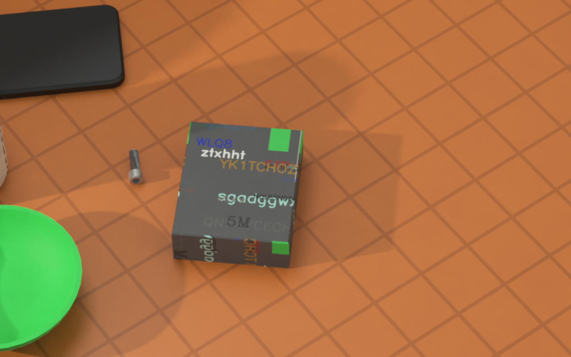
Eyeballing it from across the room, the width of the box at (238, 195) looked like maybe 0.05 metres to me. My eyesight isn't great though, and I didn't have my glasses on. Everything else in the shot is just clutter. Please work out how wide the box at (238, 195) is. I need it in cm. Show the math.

Depth ≈ 124.1 cm
Opposite edges: (179, 189), (297, 199)
Size in the image = √((297 − 179)² + (199 − 189)²) = 118 px
Focal length ≈ 2020 px
True size = depth × size in the image / focal length = 124.1 × 118 / 2020 = 7.2 cm
